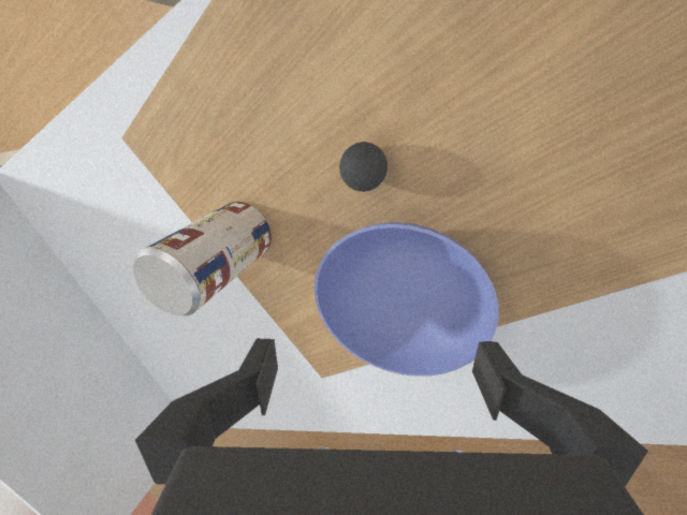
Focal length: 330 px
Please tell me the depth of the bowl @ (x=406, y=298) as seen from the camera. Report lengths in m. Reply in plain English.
It's about 0.335 meters away.
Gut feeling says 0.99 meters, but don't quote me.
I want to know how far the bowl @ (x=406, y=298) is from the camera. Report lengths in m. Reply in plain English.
Close to 0.335 meters.
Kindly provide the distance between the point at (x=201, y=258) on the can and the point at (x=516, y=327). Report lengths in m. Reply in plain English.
Around 0.296 meters, point to point.
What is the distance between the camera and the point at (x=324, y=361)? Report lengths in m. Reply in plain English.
The depth is 0.428 meters.
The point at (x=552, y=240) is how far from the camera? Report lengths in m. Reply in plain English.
Estimated at 0.266 meters.
